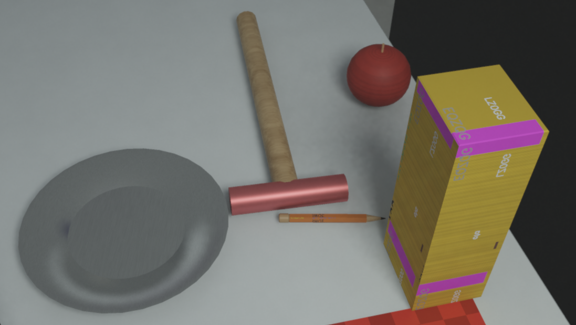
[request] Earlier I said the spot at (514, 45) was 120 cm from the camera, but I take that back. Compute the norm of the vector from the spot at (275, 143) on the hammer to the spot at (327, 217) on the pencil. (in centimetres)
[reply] roughly 9.4 cm
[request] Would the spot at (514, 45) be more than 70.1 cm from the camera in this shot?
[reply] yes
